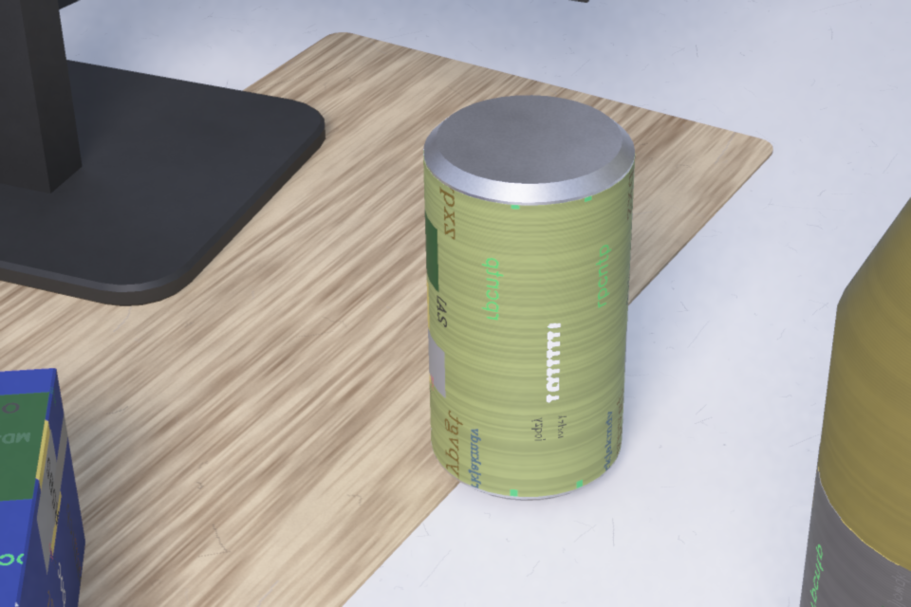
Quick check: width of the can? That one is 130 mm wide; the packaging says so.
130 mm
